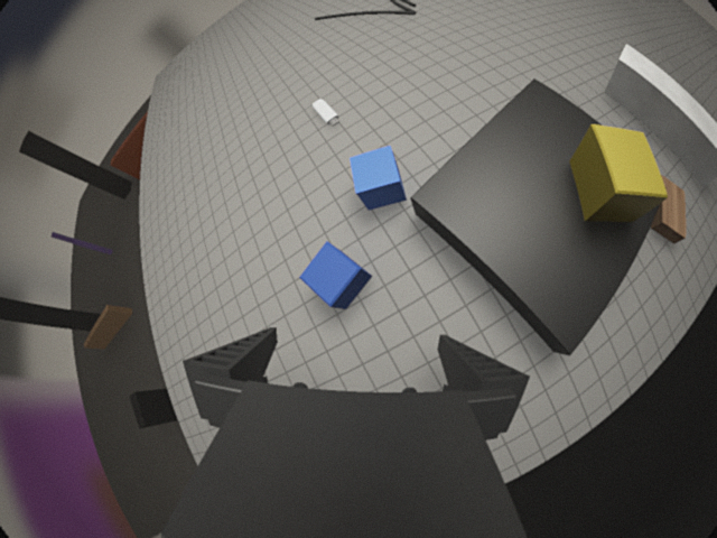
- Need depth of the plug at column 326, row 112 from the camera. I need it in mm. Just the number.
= 234
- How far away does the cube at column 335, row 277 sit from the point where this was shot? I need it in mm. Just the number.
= 171
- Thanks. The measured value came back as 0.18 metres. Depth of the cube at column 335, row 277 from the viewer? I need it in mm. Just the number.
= 180
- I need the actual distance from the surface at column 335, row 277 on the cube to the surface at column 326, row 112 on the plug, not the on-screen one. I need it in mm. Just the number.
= 179
